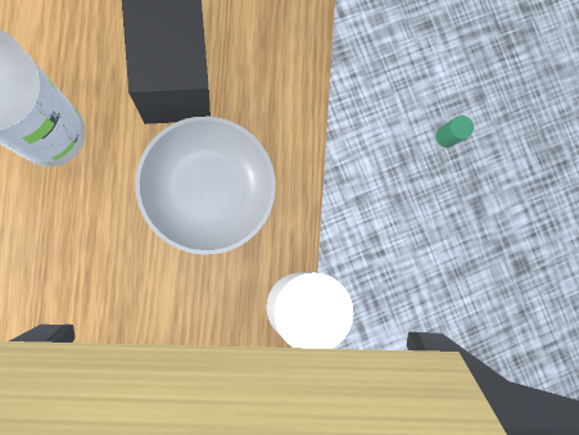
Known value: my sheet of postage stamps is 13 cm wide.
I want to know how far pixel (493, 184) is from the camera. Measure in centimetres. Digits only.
40.3
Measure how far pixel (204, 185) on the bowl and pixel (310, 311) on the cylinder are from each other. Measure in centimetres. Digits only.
12.4
